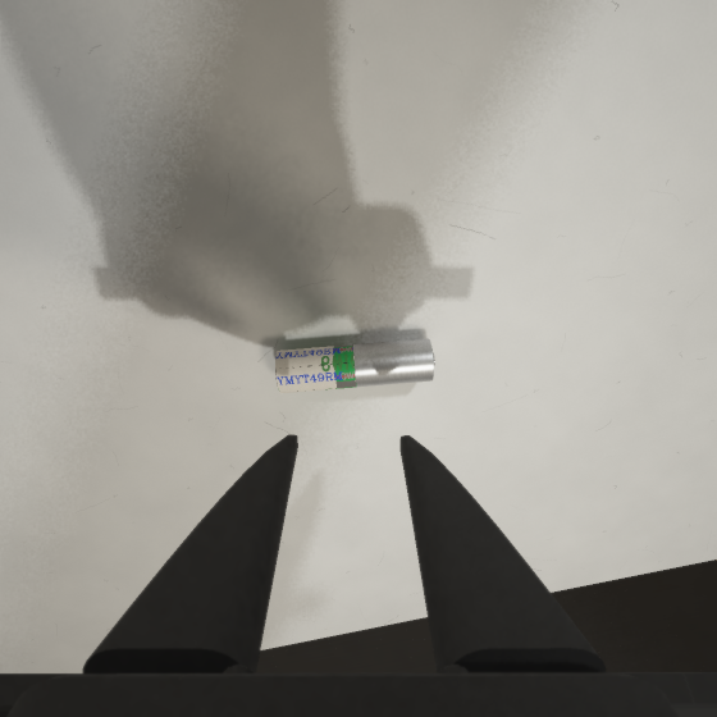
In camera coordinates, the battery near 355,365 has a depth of 7.5in.
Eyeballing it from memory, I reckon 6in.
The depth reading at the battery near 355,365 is 7.5in.
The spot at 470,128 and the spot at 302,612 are 11.7in apart.
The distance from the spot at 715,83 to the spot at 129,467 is 11.4in.
